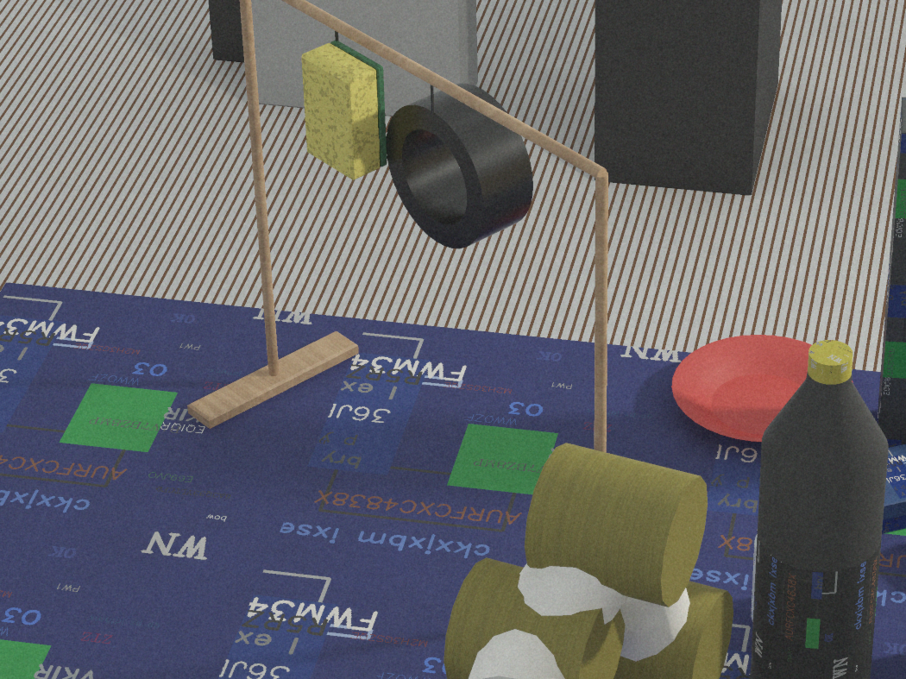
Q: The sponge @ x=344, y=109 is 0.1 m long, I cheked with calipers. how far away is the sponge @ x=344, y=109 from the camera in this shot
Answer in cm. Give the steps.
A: True span ≈ 10.0 cm (as stated)
Endpoints: (341, 43), (349, 177)
Span in pixels = √((349 − 341)² + (177 − 43)²) = 134 px
Focal length ≈ 2800 px
Distance = focal length × true span ÷ span in pixels = 2800 × 10.0 ÷ 134 = 209.0 cm
